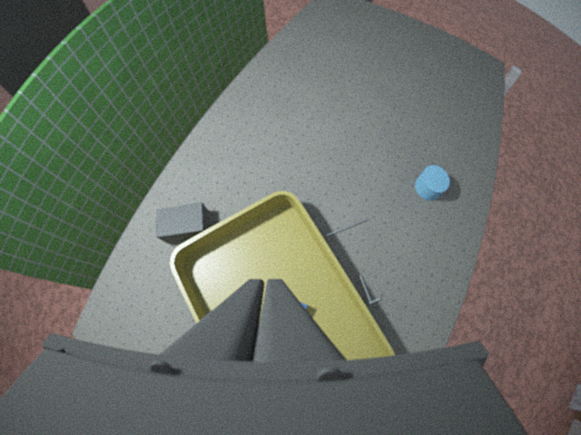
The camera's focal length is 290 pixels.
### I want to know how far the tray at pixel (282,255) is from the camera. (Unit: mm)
Approximately 416 mm.

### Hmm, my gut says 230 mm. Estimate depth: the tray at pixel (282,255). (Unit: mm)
Approximately 416 mm.

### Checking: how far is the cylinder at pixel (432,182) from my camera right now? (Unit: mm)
Approximately 410 mm.

